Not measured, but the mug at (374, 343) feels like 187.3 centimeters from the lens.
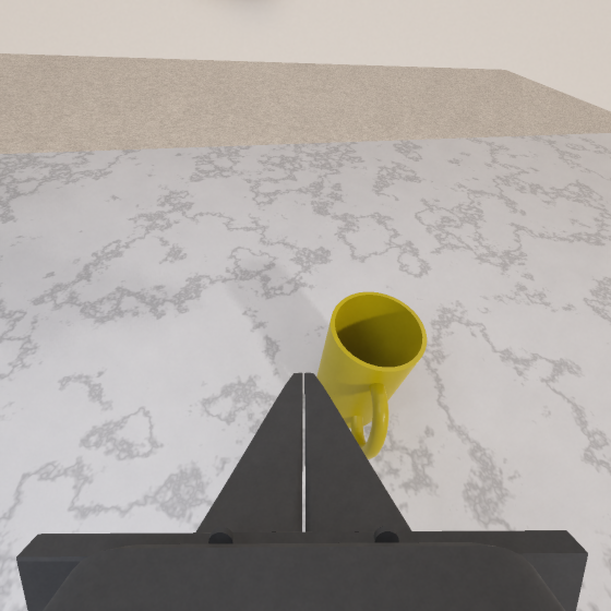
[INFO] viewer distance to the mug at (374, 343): 26.2 centimeters
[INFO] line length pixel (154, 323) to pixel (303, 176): 39.3 centimeters
